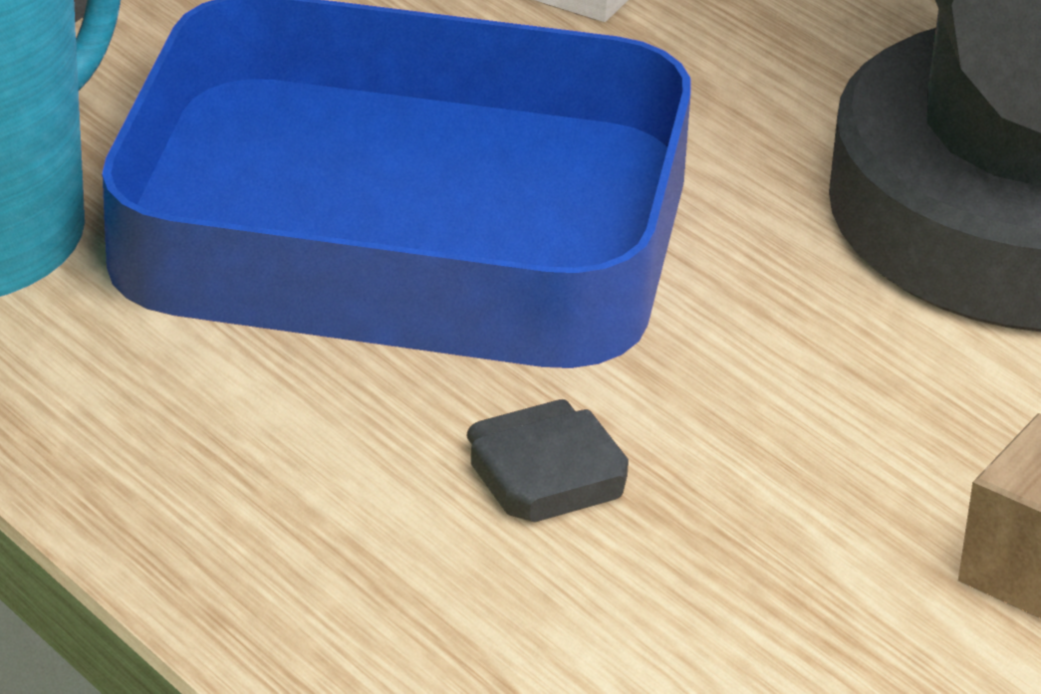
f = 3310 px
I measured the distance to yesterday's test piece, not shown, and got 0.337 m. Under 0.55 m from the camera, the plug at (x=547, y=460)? No.
